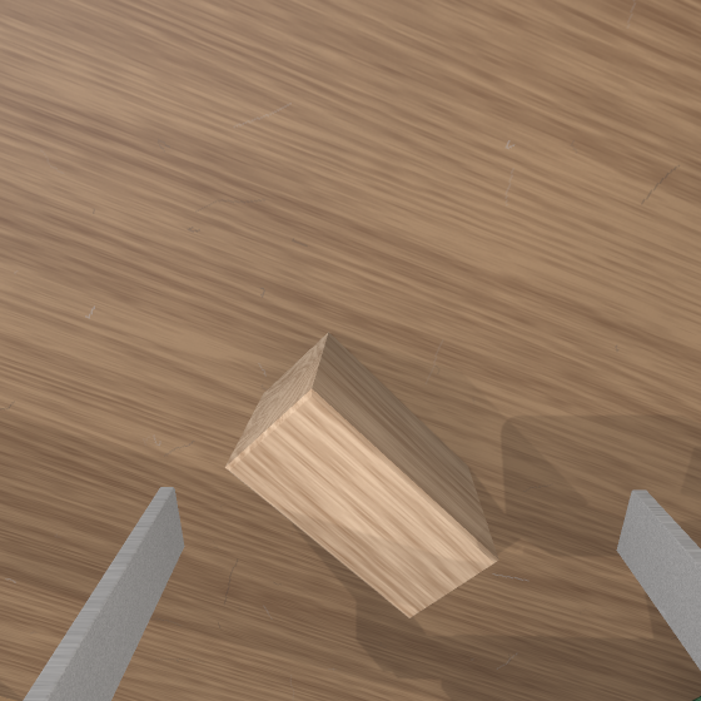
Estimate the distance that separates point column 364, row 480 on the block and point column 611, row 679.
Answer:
about 16.6cm
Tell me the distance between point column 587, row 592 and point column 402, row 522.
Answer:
about 10.8cm
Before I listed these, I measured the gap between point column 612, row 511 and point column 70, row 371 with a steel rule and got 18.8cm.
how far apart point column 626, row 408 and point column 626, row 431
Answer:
about 0.8cm
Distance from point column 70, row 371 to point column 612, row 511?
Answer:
18.8cm
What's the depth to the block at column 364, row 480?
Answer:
about 10.7cm
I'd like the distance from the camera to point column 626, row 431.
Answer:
about 14.6cm
